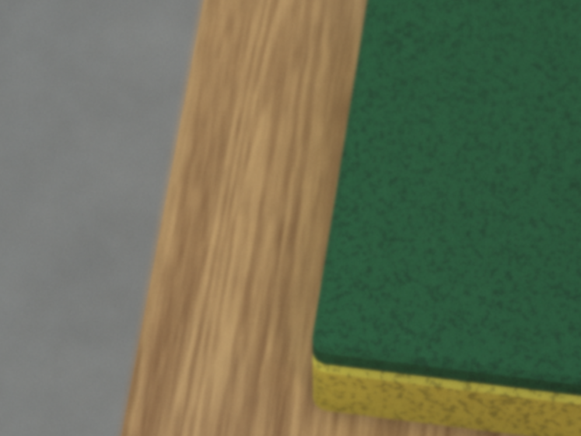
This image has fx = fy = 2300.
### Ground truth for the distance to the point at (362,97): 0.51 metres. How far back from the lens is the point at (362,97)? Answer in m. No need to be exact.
0.51 metres.

